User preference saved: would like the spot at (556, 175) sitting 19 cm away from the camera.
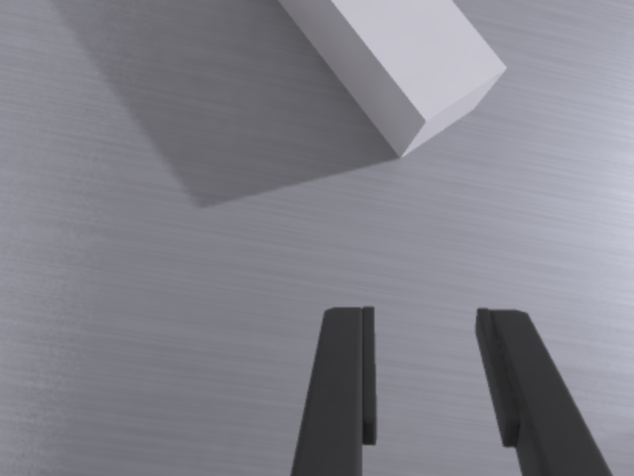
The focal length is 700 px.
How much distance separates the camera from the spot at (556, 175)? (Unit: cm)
22.7 cm, roughly.
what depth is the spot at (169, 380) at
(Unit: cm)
19.3 cm or so.
